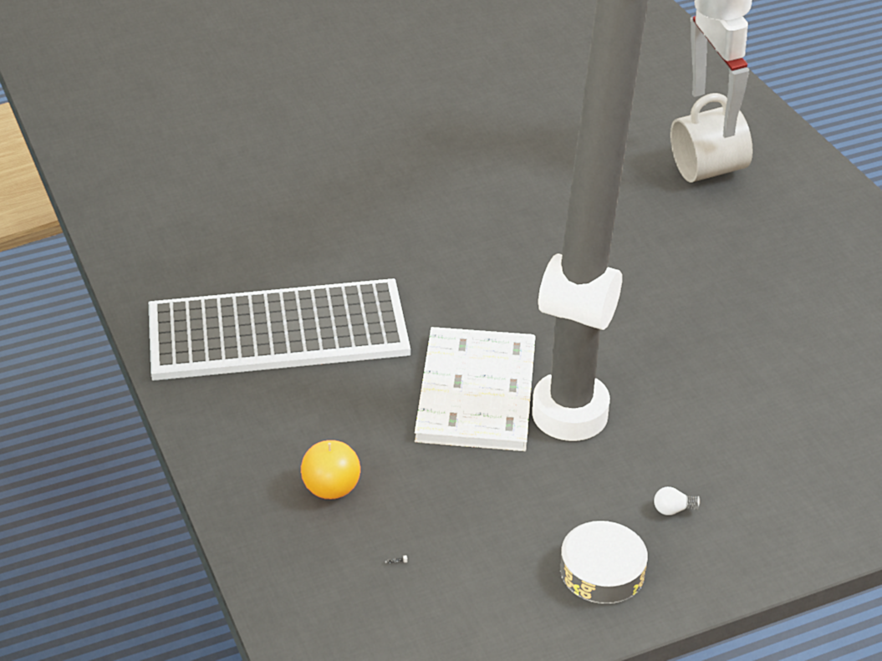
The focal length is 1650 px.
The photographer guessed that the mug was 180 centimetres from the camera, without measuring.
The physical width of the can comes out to 8 centimetres.
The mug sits 214 centimetres from the camera.
